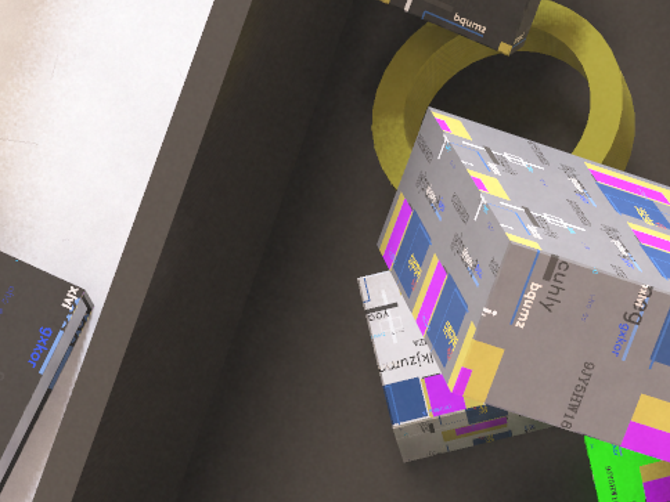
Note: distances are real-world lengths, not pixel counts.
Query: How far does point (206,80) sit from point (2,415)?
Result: approx. 0.23 m
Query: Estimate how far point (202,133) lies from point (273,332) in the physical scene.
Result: approx. 0.22 m
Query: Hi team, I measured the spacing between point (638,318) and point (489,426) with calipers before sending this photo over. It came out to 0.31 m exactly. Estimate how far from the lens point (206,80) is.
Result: approx. 1.73 m
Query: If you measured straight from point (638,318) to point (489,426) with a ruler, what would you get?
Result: 0.31 m
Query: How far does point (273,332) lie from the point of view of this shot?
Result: approx. 1.93 m
